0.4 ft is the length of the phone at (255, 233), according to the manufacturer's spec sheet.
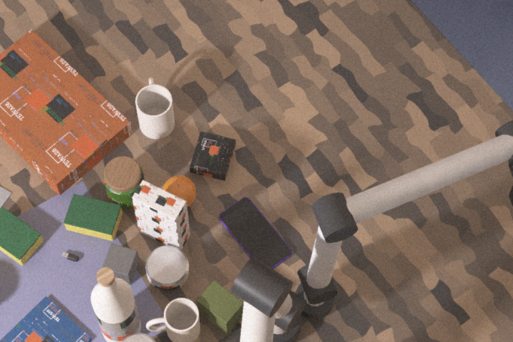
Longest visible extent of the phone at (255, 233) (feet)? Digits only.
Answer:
0.4
